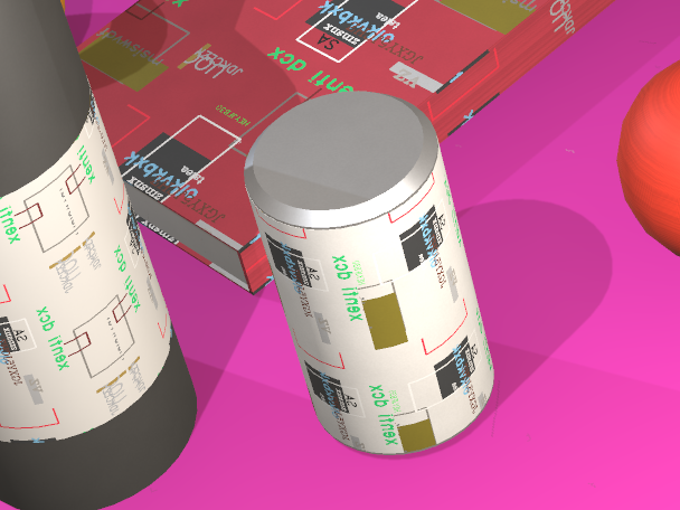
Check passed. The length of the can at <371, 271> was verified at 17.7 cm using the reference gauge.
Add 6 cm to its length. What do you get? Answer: 23.7 cm
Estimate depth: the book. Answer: 154.9 cm
